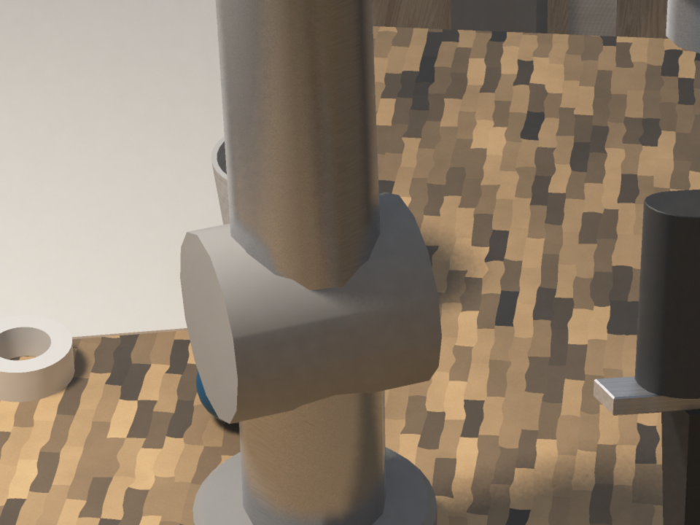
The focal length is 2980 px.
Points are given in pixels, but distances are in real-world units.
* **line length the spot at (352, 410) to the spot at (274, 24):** 0.2 m
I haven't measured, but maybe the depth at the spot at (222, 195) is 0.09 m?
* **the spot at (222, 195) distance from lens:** 1.59 m
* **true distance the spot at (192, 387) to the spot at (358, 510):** 0.2 m
